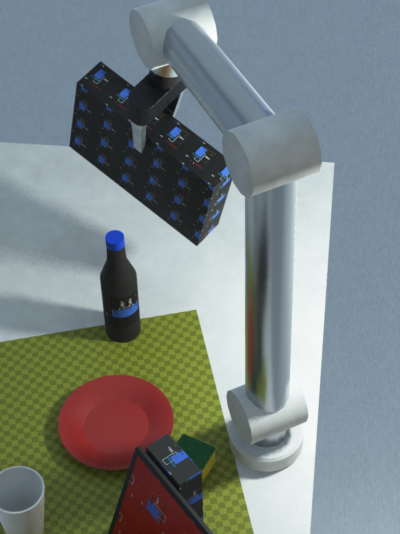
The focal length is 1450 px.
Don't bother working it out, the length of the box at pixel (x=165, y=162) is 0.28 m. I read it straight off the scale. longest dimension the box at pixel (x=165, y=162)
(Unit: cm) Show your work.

Real size ≈ 28.0 cm, as given
No estimate is needed, so the answer is 28.0 cm.
